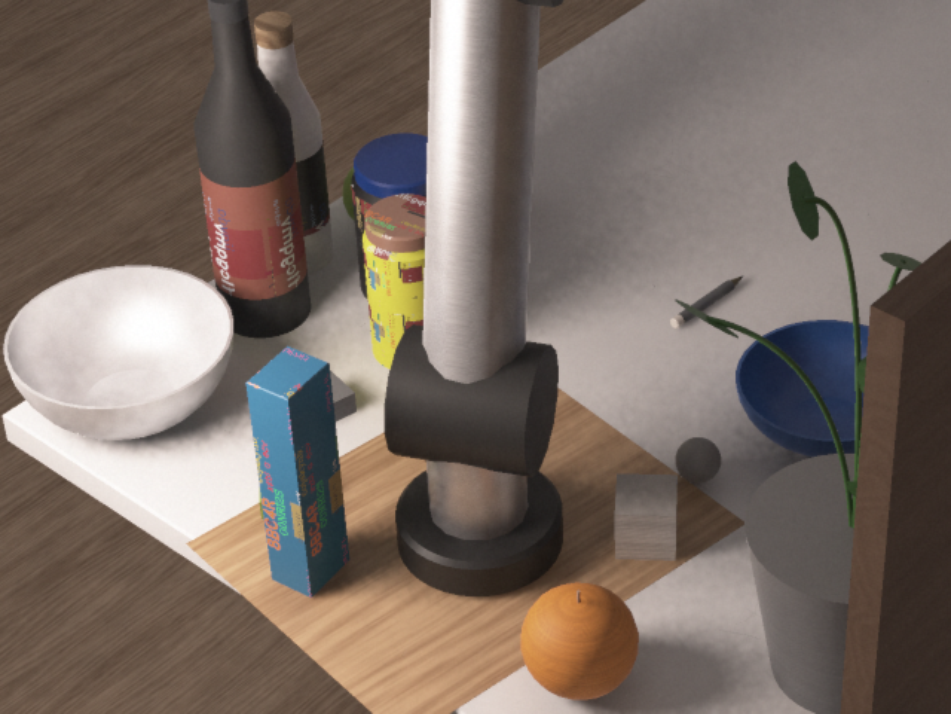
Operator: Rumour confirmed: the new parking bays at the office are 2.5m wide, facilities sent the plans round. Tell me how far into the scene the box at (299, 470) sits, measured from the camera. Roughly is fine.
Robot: 1.7m
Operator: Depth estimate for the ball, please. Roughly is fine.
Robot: 1.8m
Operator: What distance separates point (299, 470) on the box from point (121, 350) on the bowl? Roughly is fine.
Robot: 0.3m
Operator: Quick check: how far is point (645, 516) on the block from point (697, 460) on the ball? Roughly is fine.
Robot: 0.1m
